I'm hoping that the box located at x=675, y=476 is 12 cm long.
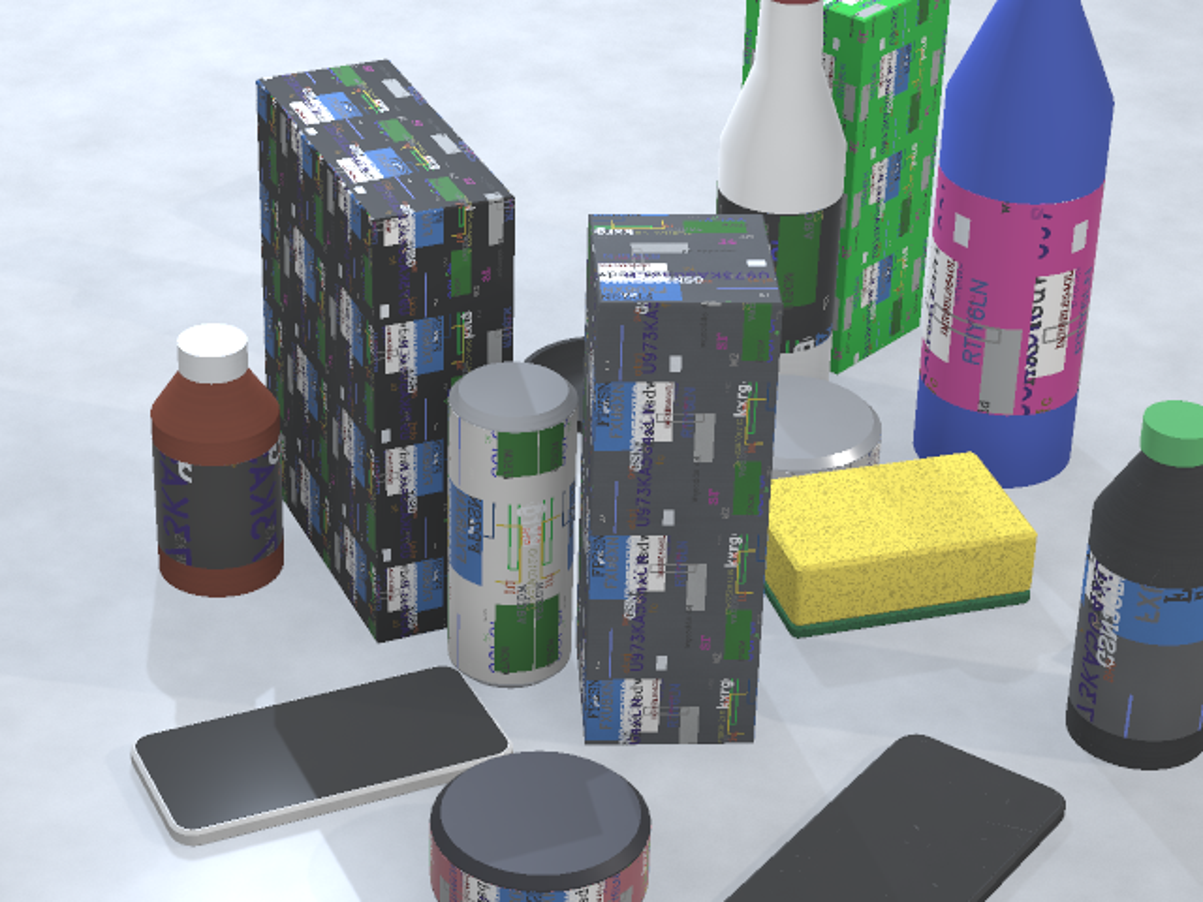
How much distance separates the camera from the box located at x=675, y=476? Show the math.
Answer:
Real size ≈ 22.0 cm
Opposite edges: (671, 743), (686, 215)
Size in the image = √((686 − 671)² + (743 − 215)²) = 528 px
Focal length ≈ 3100 px
Distance = focal length × real size ÷ size in the image = 3100 × 22.0 ÷ 528 = 129.2 cm
